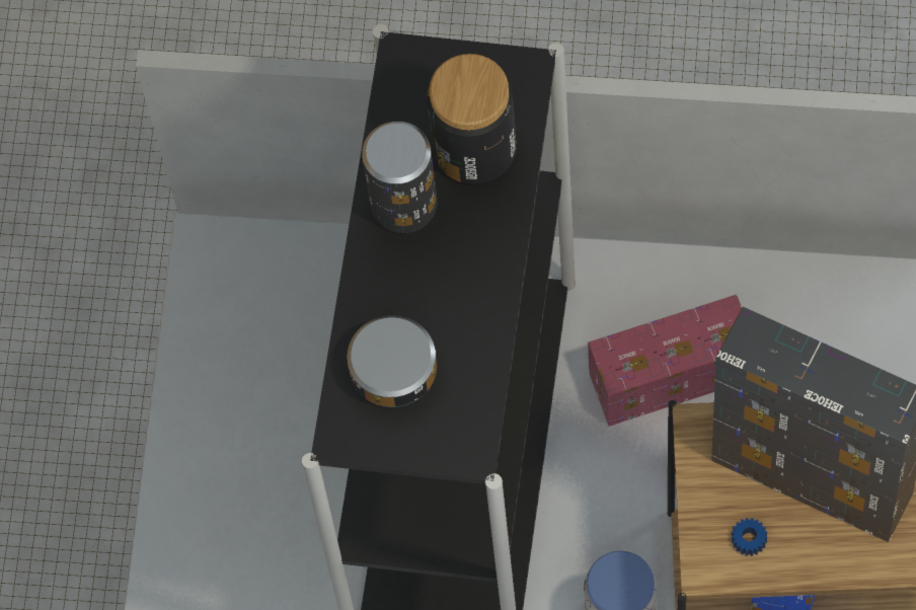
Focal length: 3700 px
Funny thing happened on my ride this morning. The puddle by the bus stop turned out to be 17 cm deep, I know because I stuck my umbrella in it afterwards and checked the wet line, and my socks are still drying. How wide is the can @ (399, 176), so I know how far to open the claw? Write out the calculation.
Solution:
Depth ≈ 354.4 cm
Endpoints: (367, 181), (433, 172)
Span in the image = √((433 - 367)² + (181 - 172)²) = 67 px
True span = depth × span in the image / focal length = 354.4 × 67 / 3700 = 6.4 cm
